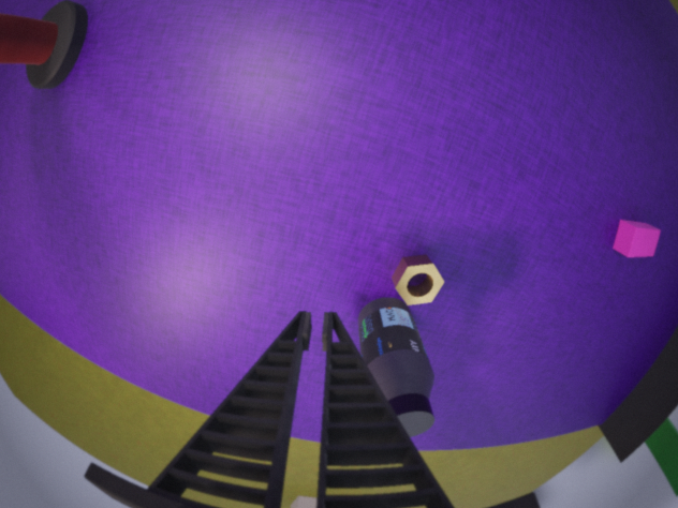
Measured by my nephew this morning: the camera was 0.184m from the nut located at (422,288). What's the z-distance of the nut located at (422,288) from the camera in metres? 0.184
